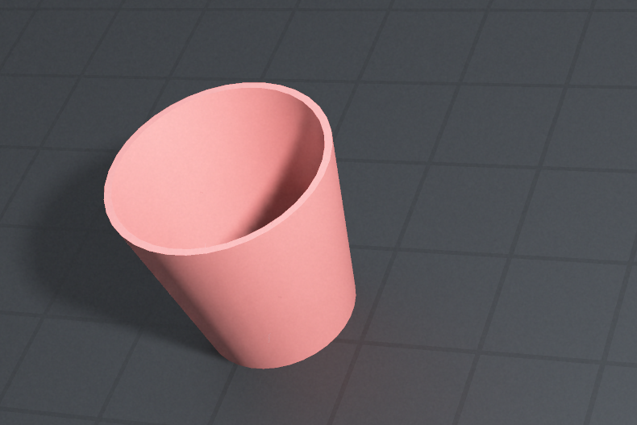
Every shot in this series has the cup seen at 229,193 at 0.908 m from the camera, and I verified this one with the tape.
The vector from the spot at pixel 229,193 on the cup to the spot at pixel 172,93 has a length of 0.16 m.
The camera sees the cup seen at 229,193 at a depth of 0.908 m.
